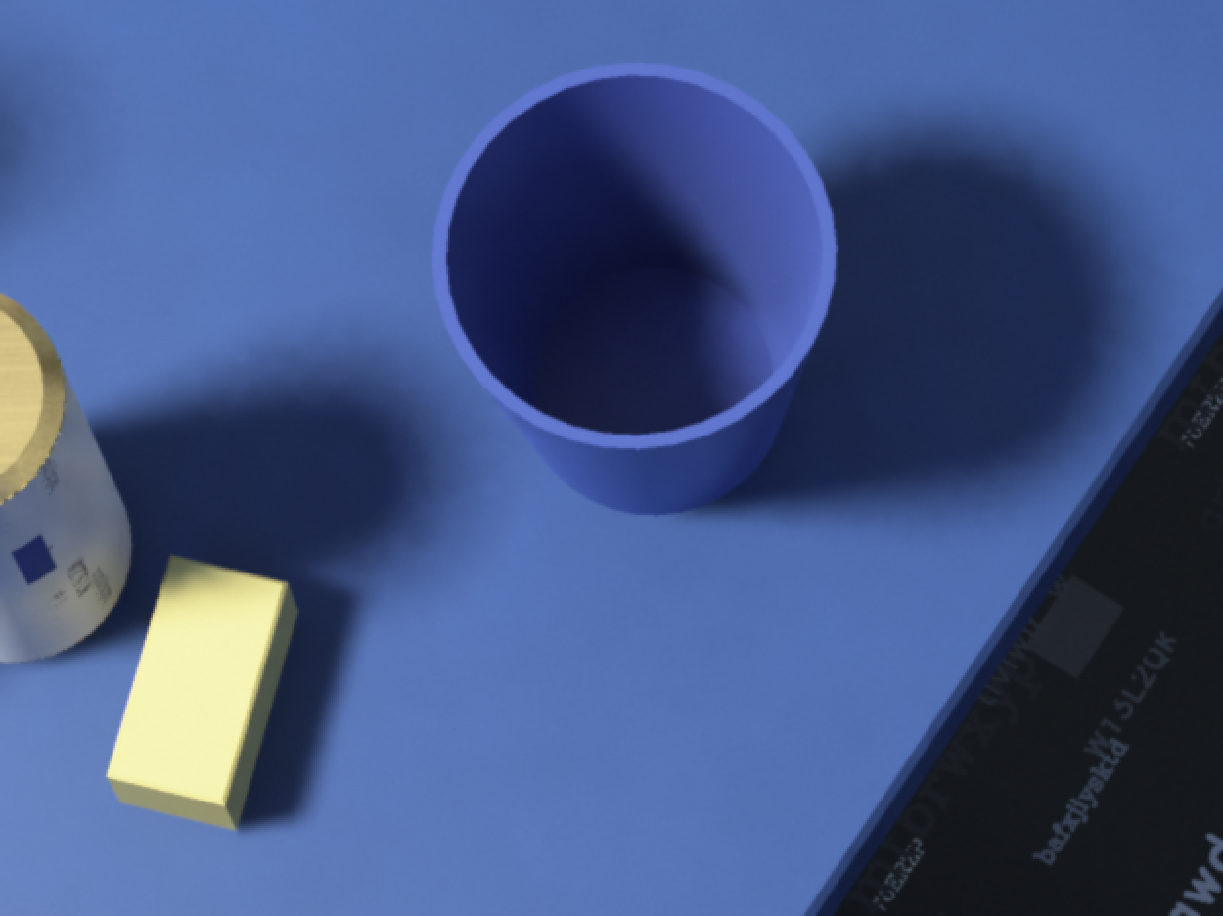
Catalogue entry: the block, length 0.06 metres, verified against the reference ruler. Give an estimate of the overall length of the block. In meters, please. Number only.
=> 0.06
